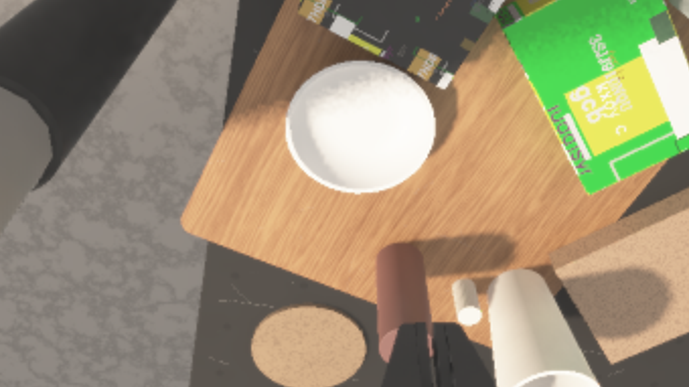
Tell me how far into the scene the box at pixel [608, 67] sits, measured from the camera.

0.407 metres.

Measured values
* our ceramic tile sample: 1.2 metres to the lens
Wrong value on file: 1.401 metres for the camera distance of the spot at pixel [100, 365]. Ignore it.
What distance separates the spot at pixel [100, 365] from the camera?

1.475 metres.

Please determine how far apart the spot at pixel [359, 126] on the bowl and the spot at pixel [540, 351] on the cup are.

0.185 metres.

